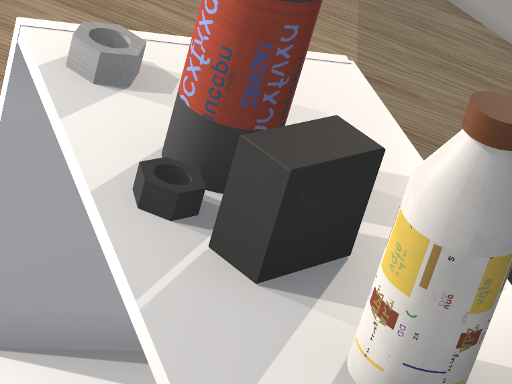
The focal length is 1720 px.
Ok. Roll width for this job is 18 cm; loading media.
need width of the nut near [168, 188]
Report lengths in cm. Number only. 3.5
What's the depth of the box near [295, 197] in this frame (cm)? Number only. 83.7
